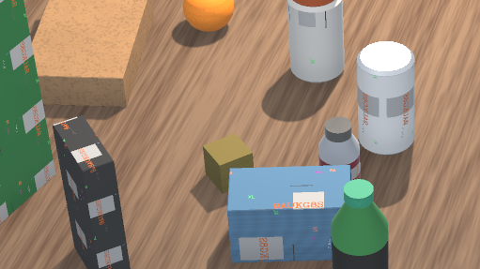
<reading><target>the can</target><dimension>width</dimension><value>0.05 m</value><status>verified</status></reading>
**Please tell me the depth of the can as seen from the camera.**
It's 1.47 m away.

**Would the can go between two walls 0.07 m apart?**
Yes

